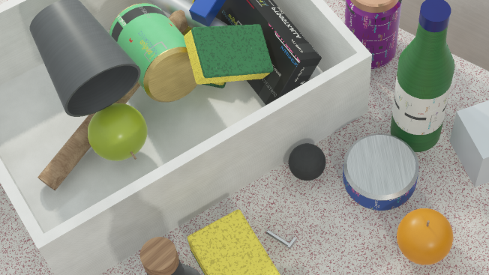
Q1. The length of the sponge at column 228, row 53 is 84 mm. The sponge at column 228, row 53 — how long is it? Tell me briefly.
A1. 84 mm.

